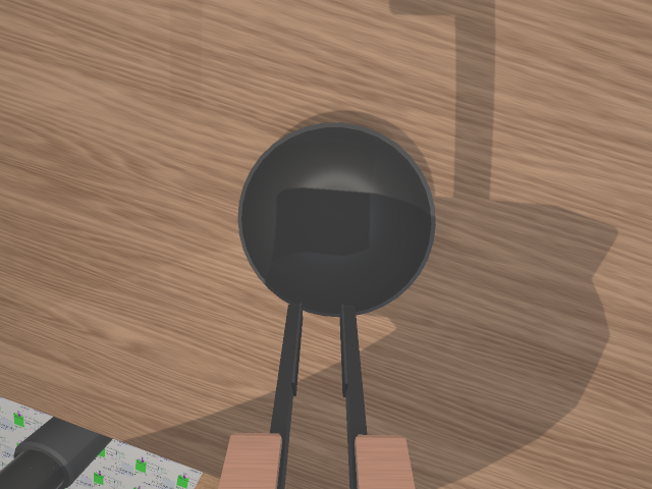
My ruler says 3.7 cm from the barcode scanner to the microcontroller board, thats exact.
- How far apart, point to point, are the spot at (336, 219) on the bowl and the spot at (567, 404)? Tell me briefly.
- About 28.4 cm, straight-line.
